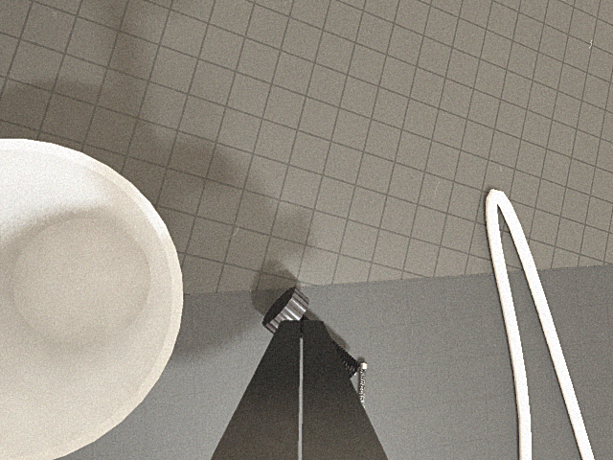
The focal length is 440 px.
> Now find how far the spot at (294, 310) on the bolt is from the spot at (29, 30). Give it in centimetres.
about 17.7 cm
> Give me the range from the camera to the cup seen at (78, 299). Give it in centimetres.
about 19.6 cm
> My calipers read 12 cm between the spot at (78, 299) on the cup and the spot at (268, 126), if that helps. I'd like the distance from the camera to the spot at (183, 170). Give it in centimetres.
about 21 cm
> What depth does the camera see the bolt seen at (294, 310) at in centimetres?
about 19.6 cm
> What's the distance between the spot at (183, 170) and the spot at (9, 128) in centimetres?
about 7.6 cm
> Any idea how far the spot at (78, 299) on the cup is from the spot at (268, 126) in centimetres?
12 cm
